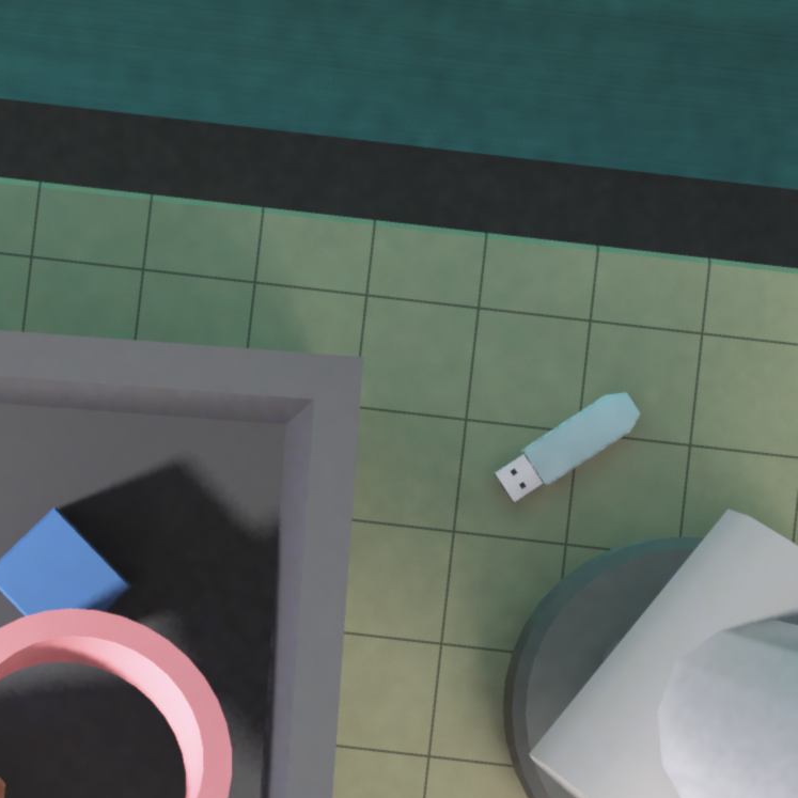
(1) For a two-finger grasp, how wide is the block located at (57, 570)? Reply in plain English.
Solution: roughly 0.031 metres
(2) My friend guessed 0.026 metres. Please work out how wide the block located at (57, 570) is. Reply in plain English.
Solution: 0.031 metres or so.
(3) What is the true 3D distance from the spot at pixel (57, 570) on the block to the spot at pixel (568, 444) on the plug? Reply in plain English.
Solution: Around 0.177 metres, point to point.
